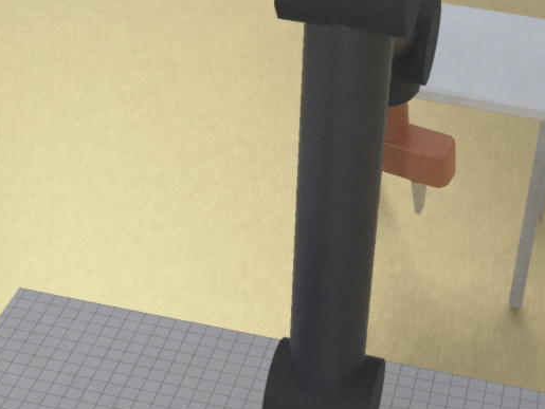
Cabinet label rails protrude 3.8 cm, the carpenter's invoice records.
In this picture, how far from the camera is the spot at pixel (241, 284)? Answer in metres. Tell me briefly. About 2.772 meters.
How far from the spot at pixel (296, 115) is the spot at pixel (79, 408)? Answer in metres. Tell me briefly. Just about 2.034 meters.
